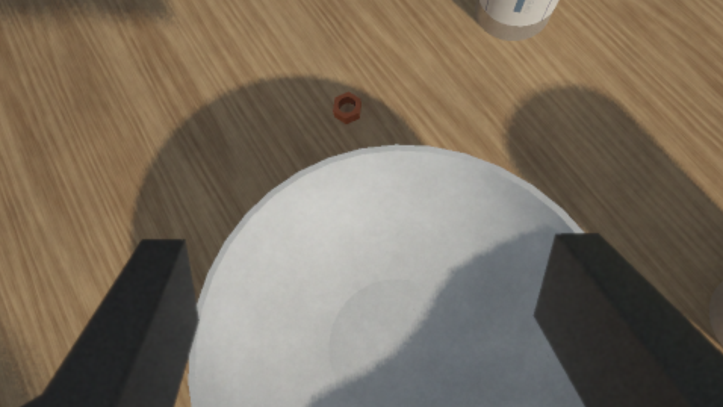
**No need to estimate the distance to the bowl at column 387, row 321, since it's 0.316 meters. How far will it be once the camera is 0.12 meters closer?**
0.196 meters.

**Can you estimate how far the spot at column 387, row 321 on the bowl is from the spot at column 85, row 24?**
0.358 meters.

